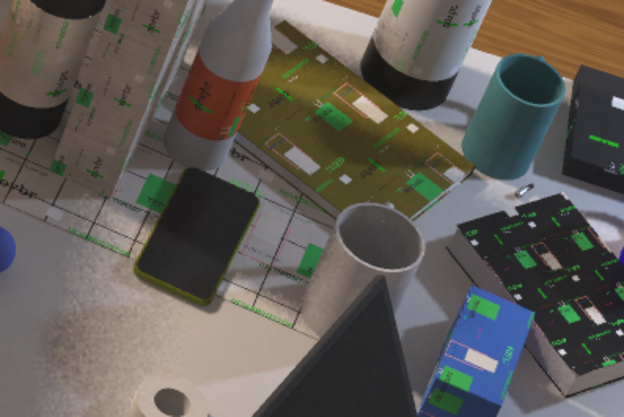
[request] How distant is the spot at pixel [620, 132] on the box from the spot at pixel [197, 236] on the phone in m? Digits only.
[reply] 0.47
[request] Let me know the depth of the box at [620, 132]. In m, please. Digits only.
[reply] 4.06
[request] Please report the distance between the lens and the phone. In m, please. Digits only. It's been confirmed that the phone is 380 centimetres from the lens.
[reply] 3.8
